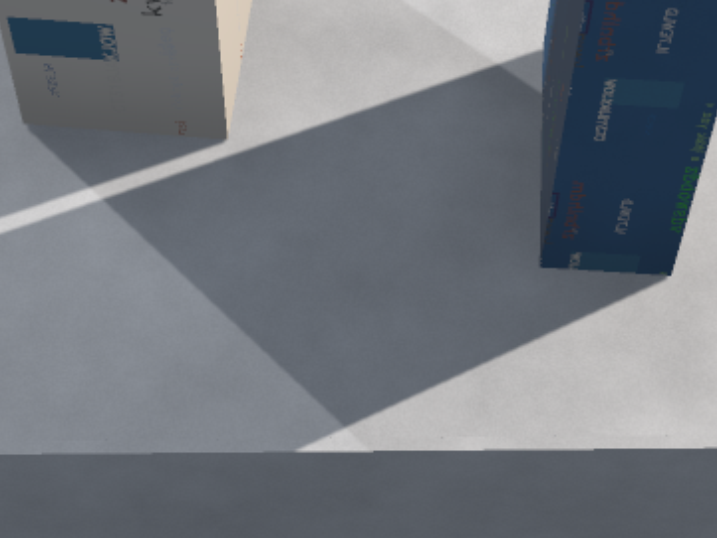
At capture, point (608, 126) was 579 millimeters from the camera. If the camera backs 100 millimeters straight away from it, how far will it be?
679 millimeters.
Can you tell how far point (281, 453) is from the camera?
Approx. 607 millimeters.
